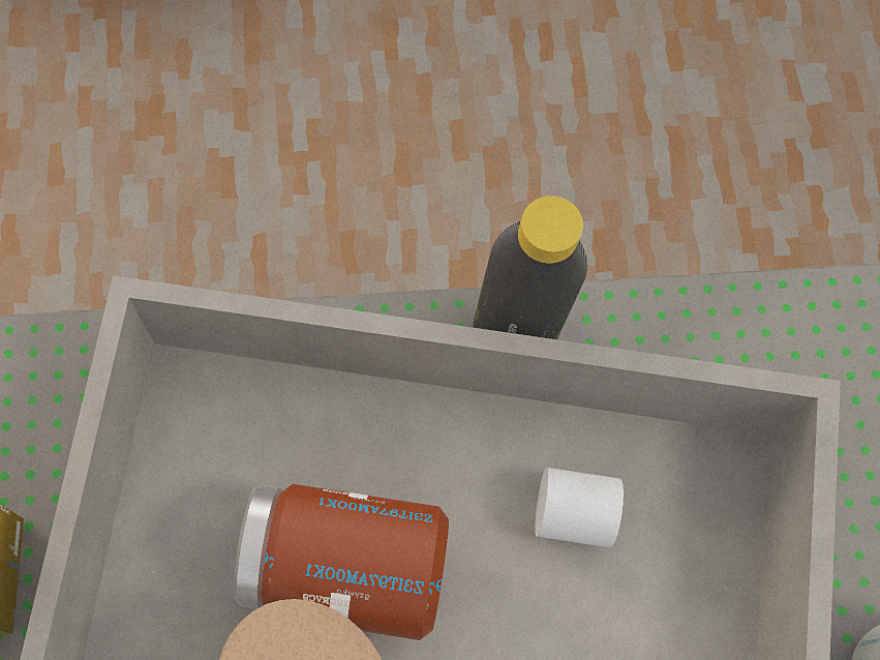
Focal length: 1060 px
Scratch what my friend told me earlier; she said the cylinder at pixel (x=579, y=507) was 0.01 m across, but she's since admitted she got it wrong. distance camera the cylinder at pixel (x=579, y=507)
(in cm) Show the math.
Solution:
True span ≈ 4.6 cm
Endpoints: (538, 501), (621, 514)
Span in the image = √((621 - 538)² + (514 - 501)²) = 84 px
Depth = focal length · true span / span in the image = 1060 · 4.6 / 84 = 58.0 cm
